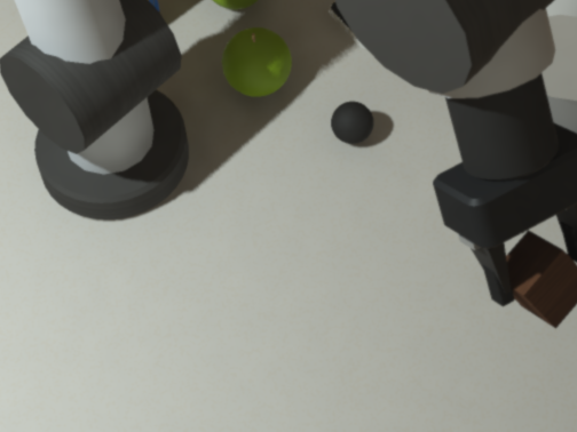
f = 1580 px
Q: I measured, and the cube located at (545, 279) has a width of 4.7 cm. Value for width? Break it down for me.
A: Actual size ≈ 4.7 cm (from the question)
There's nothing to calculate: the width is 4.7 cm.
